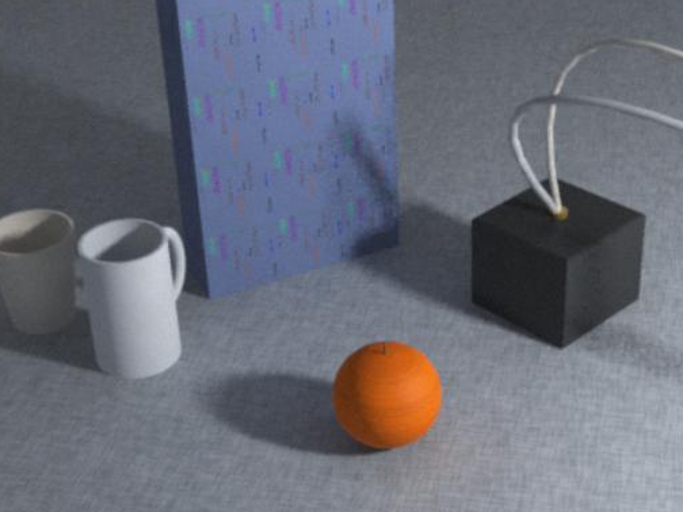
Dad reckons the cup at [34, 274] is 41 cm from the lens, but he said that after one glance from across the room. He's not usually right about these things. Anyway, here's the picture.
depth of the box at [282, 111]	116.5 cm.
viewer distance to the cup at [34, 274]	114.6 cm.
